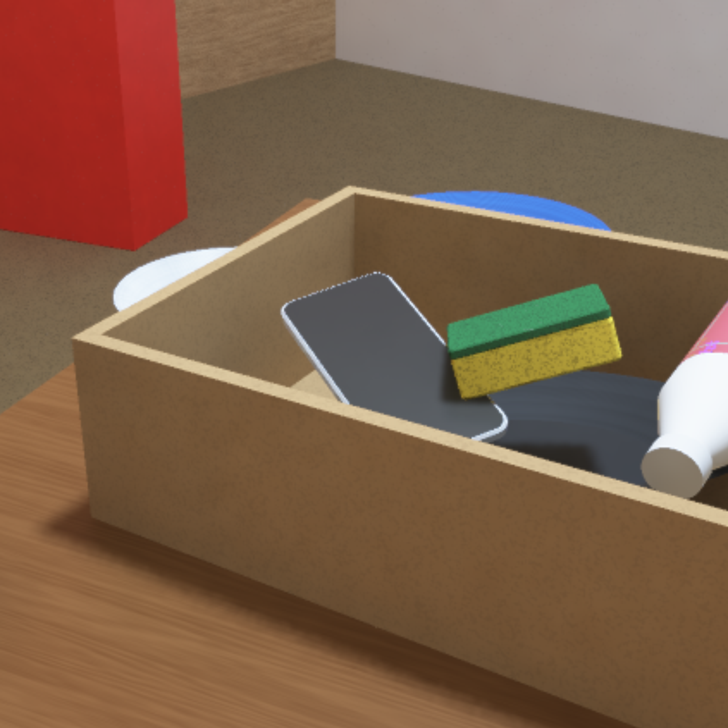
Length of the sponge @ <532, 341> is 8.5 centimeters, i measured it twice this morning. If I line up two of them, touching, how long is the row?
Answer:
It works out to 17 centimeters.
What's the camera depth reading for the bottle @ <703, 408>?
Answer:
64.2 centimeters from the camera.
